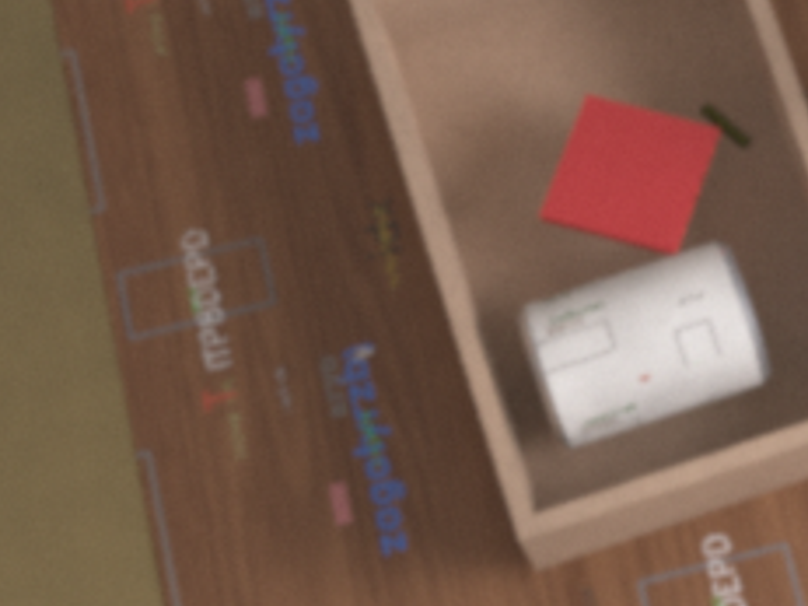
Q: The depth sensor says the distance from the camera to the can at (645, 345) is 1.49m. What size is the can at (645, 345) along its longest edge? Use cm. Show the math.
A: Depth = 149.0 cm (given)
Edges: (540, 380), (749, 310)
Apparent size = sqrt((749 - 540)**2 + (380 - 310)**2) = 220 px
Focal length ~ 3020 px
Actual size = depth * apparent size / focal length = 149.0 * 220 / 3020 = 10.9 cm
